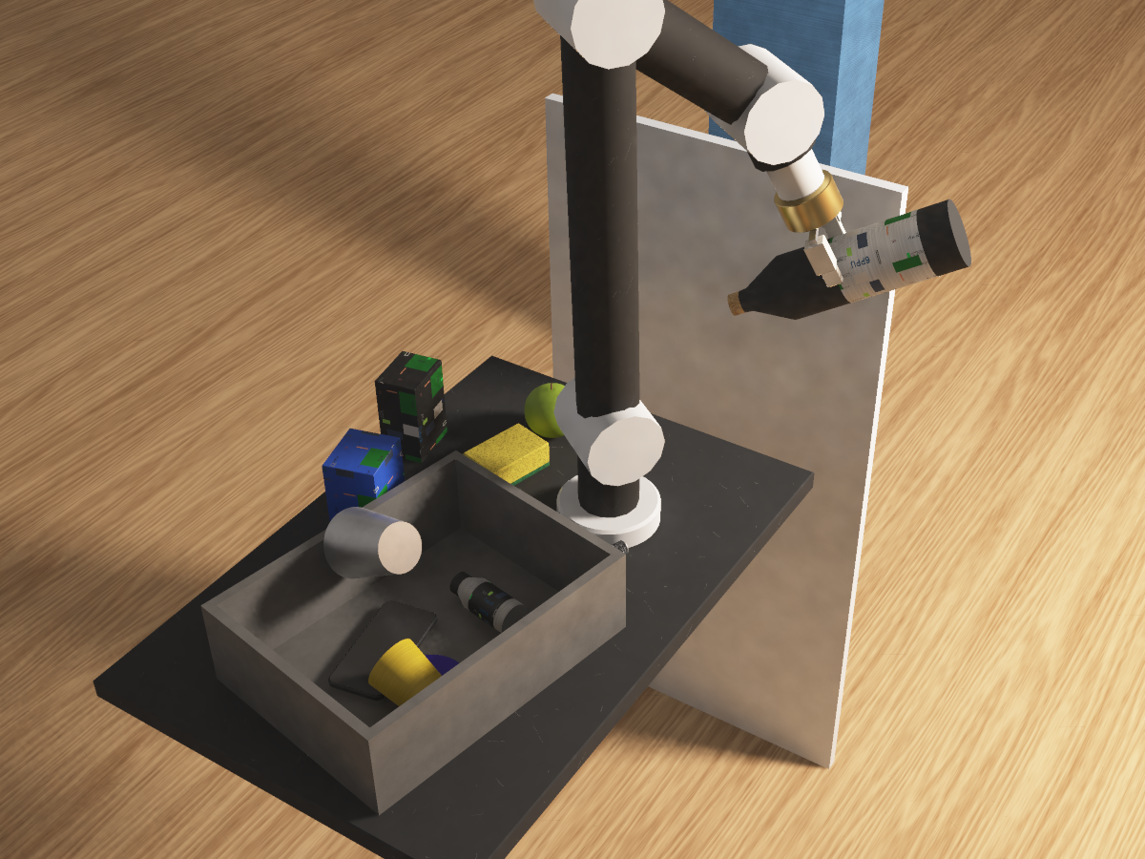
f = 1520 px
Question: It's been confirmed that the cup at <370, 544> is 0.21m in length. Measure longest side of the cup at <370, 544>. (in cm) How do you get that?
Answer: True size ~ 21.0 cm (from the question)
So the length is 21.0 cm.
